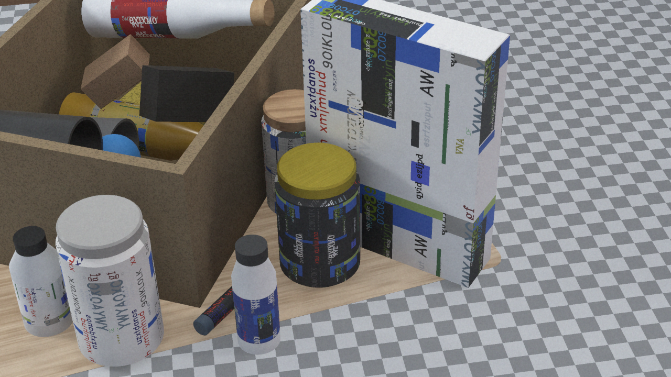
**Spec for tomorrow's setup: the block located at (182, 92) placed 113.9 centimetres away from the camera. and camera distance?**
approximately 125.3 centimetres

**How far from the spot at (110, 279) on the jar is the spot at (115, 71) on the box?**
approximately 36.7 centimetres

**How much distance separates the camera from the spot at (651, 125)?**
approximately 137.5 centimetres

